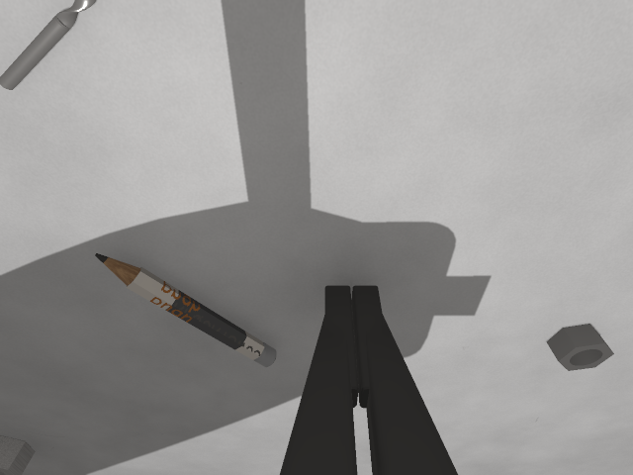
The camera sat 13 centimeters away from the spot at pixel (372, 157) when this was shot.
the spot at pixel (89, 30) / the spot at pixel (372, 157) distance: 10 centimeters
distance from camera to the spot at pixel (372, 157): 13 centimeters
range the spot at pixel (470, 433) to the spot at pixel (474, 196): 24 centimeters
